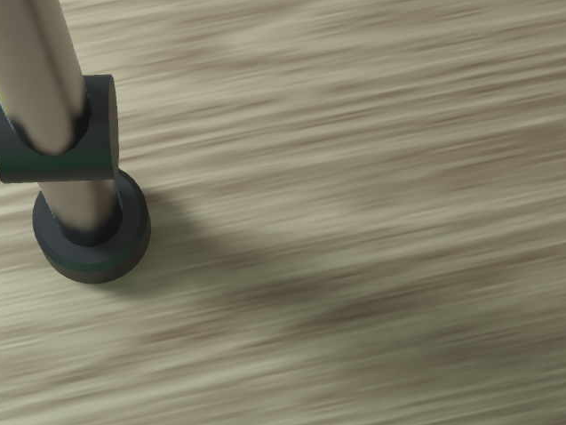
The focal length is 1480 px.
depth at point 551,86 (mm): 947
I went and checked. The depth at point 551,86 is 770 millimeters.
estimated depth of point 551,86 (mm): 770
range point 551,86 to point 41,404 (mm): 305
